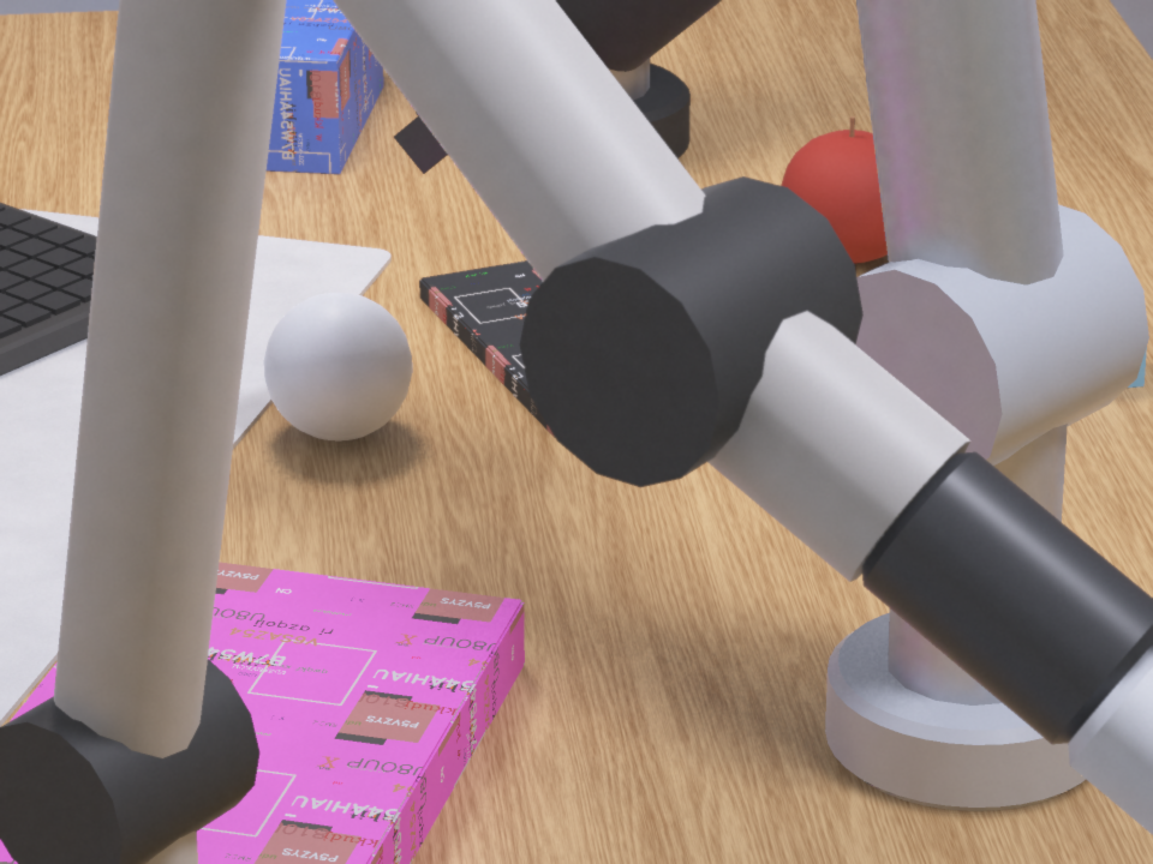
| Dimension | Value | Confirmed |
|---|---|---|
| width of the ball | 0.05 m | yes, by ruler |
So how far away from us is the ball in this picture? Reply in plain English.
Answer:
In camera coordinates, the ball has a depth of 1.29 m.
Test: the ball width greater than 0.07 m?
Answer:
no
